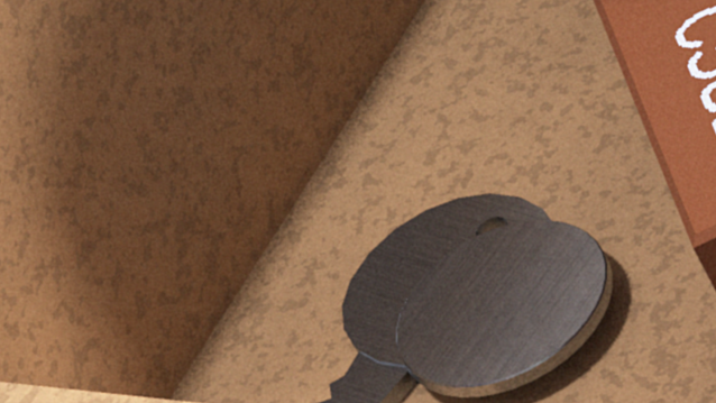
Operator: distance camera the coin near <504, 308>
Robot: 543 millimetres
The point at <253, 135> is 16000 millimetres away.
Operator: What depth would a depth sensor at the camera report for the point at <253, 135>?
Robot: 16000 millimetres can't be right. It looks like about 574 millimetres.
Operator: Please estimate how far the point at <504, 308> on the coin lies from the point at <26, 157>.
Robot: 57 millimetres
